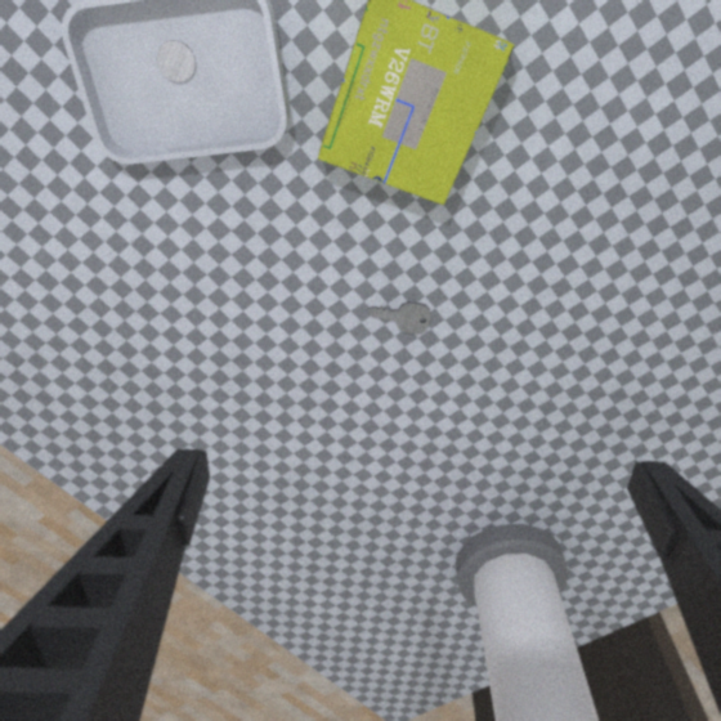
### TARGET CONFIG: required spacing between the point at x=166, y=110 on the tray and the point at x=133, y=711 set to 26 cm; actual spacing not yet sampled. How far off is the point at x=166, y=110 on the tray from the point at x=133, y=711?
Just about 34 cm.

